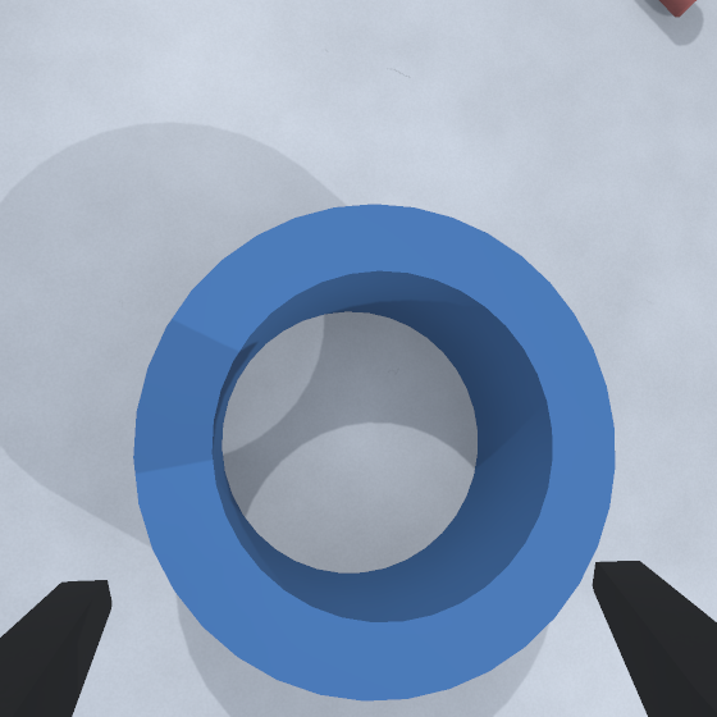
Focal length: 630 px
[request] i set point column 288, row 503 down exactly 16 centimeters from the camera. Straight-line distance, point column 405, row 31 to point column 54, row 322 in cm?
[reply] approx. 12.6 centimeters
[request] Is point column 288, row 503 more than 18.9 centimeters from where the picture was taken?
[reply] no
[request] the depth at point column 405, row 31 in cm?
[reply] approx. 18.1 centimeters
